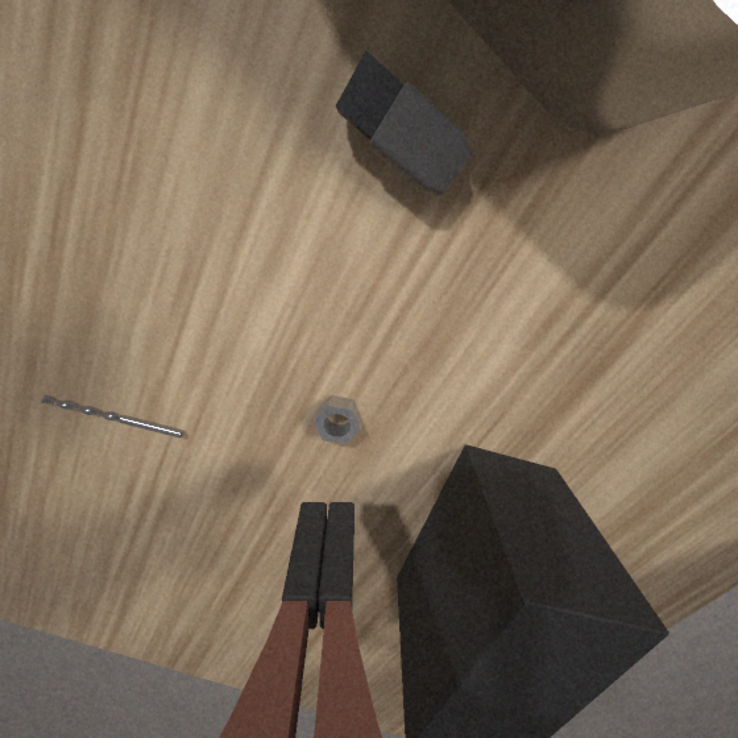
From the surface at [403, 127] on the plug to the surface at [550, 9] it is 4.2cm.
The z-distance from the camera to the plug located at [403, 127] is 10.6cm.
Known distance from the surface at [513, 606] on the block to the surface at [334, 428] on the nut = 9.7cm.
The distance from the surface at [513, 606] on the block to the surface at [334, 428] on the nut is 9.7cm.
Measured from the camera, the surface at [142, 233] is 13.6cm away.
